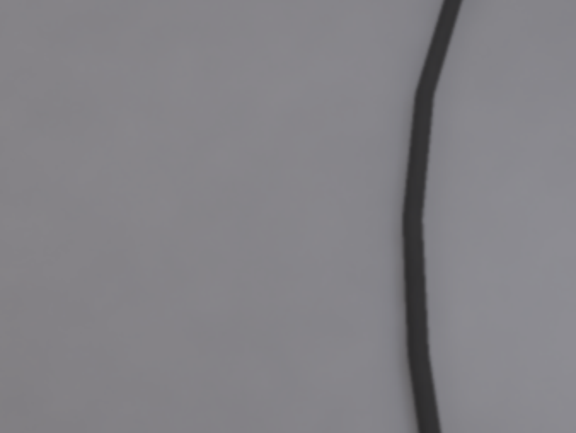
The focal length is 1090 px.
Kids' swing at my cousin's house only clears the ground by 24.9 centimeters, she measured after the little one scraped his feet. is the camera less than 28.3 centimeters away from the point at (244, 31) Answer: yes
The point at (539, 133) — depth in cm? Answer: 23.1
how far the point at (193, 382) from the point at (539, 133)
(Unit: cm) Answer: 8.9
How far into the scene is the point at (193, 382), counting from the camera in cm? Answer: 20.4
